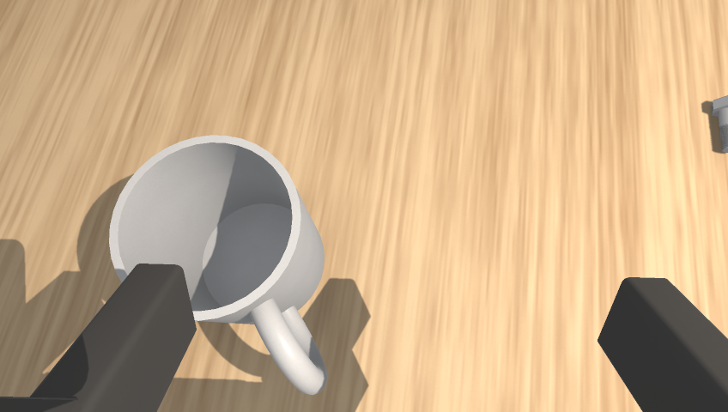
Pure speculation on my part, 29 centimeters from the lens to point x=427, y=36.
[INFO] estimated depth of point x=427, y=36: 26 centimeters
